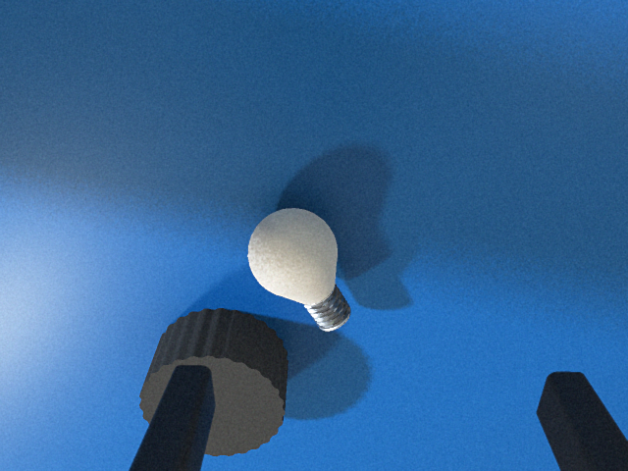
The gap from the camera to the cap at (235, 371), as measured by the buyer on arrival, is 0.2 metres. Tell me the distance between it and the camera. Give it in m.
0.2 metres from the camera.

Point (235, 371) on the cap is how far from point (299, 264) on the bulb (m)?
I get 0.055 metres.

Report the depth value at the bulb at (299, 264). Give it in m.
Depth: 0.173 metres.

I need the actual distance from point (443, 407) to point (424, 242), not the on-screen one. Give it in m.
It comes to 0.091 metres.

